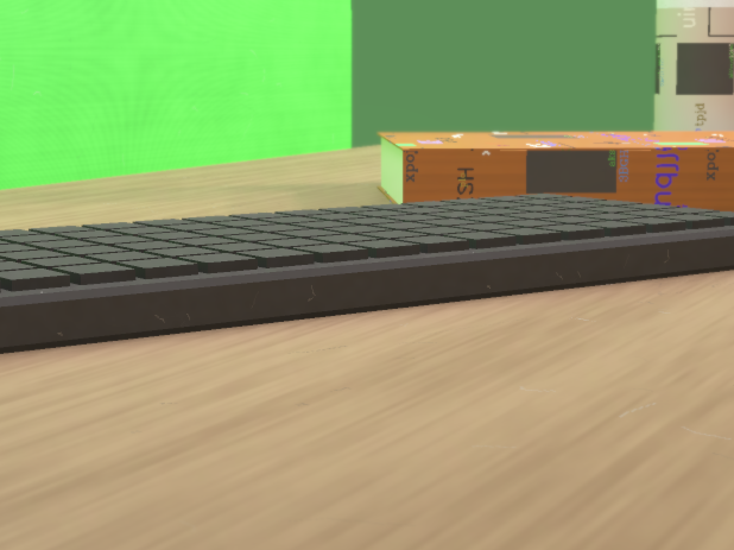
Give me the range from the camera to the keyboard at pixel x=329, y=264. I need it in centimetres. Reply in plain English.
Maybe 47.5 cm.
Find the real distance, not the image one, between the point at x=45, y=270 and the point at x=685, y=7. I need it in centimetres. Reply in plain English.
The distance is about 58.7 cm.
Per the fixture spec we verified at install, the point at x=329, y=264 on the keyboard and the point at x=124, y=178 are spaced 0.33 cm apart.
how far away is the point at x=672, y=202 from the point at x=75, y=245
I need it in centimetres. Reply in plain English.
Around 35.7 cm.
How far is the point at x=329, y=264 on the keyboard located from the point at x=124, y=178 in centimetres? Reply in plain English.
That 0.33 cm doesn't fit this picture. I'd estimate 52.7 cm.
